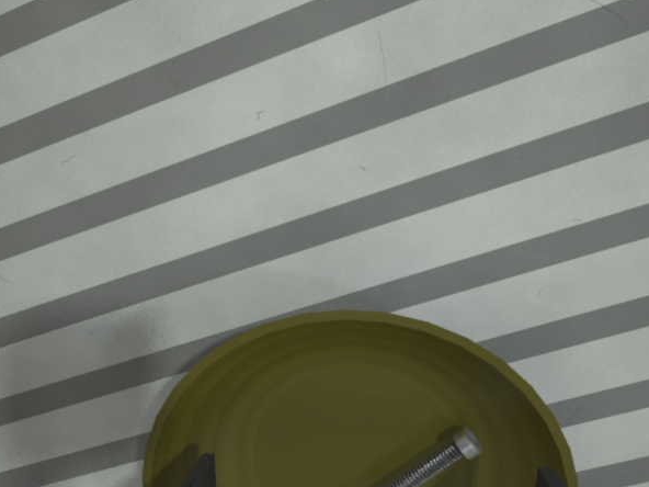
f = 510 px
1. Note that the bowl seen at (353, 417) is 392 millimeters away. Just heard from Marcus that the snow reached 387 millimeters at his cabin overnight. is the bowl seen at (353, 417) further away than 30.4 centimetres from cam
Yes.
